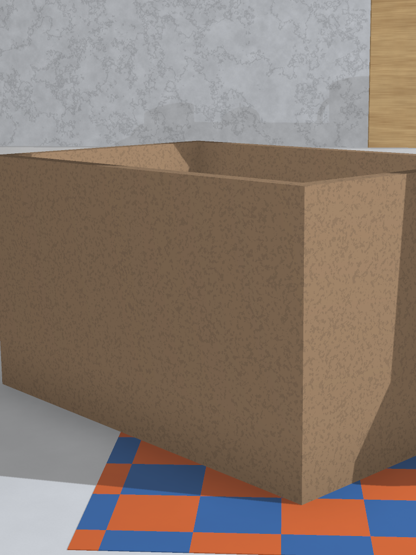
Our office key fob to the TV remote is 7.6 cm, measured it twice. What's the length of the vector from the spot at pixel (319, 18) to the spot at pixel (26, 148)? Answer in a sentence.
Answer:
The direct distance between the spot at pixel (319, 18) and the spot at pixel (26, 148) works out to 264.3 cm.
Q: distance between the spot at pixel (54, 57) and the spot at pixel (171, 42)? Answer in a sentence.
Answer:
Measured in 3D, the distance from the spot at pixel (54, 57) to the spot at pixel (171, 42) is 51.4 cm.
